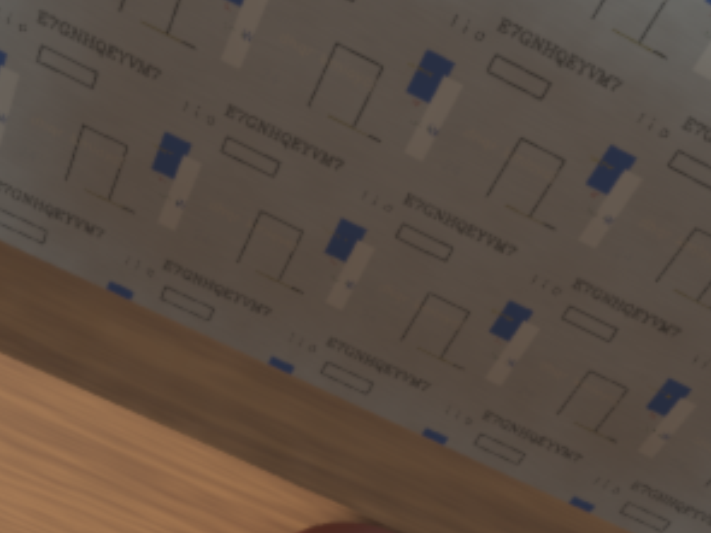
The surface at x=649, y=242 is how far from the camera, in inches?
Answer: 31.2 inches
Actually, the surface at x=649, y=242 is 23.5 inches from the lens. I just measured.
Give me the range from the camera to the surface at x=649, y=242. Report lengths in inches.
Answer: 23.5 inches
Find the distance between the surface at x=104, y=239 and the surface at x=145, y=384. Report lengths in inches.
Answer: 21.4 inches
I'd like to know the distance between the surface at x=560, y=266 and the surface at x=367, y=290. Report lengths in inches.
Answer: 5.2 inches
